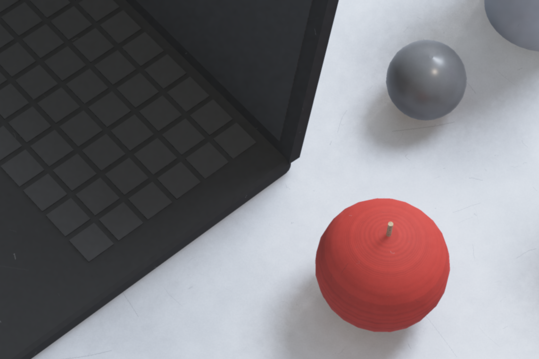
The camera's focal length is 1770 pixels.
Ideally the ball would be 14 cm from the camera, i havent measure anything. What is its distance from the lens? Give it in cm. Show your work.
Physical size ≈ 4.2 cm
Edge pixels: (390, 97), (462, 62)
Size in pixels = √((462 - 390)² + (97 - 62)²) = 80 px
Distance from the camera = focal length × physical size / size in pixels = 1770 × 4.2 / 80 = 92.9 cm
